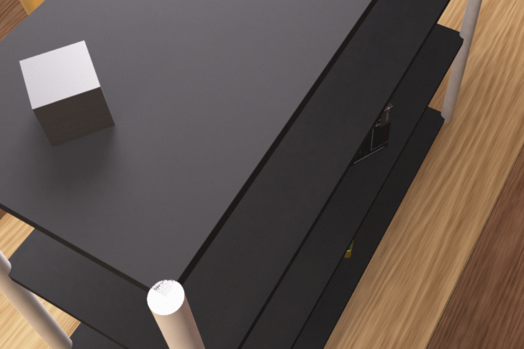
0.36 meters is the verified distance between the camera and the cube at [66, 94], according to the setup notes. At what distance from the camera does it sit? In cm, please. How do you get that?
Distance = 36.0 cm (your figure)
So the depth is 36.0 cm.
